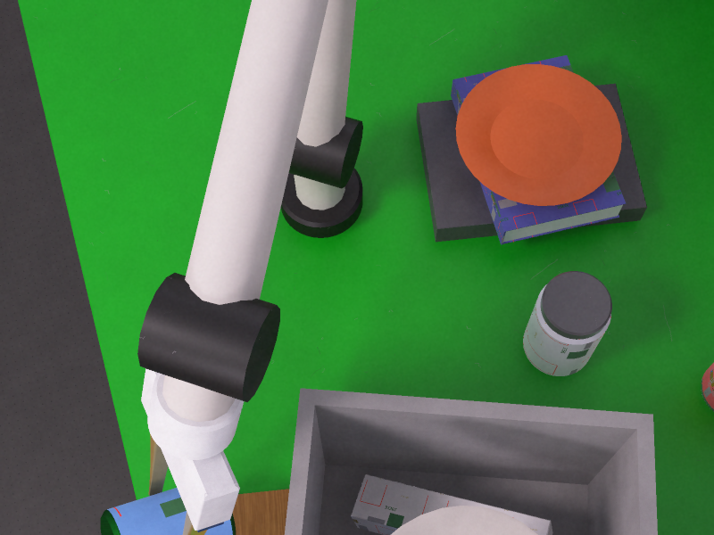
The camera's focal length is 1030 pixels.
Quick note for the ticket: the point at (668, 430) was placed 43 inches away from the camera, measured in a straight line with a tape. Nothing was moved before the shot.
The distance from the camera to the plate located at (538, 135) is 45.6 inches.
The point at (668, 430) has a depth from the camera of 43 inches.
